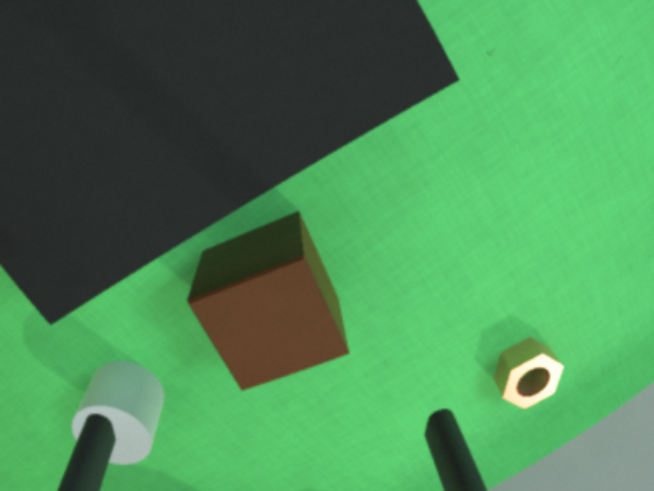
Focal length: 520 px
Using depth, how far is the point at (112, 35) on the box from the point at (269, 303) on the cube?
3.4 inches
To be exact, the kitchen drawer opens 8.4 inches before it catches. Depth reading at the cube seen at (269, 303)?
5.9 inches
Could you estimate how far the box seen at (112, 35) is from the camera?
3.7 inches
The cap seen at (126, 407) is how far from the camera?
6.9 inches
